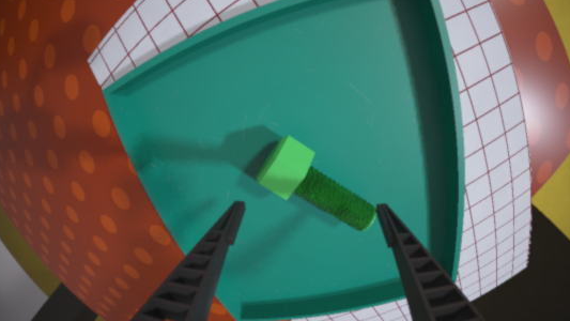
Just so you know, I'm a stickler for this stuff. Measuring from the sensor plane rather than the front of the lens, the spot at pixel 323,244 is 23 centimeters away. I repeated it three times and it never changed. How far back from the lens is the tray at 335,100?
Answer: That's 17.7 centimeters.
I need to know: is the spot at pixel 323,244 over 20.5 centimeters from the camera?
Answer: Yep.
